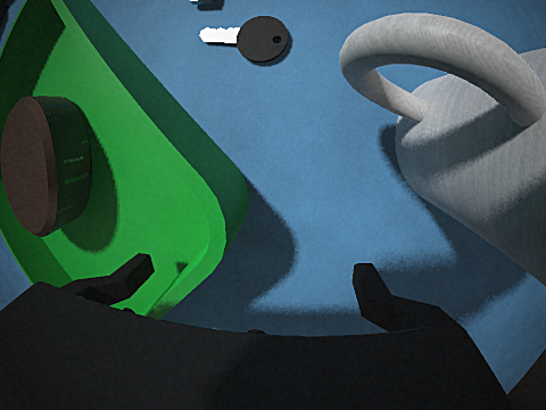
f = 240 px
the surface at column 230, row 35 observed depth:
3.6 inches
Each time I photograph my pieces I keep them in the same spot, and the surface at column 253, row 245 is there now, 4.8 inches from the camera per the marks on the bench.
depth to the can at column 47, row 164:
3.3 inches
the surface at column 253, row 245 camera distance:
4.8 inches
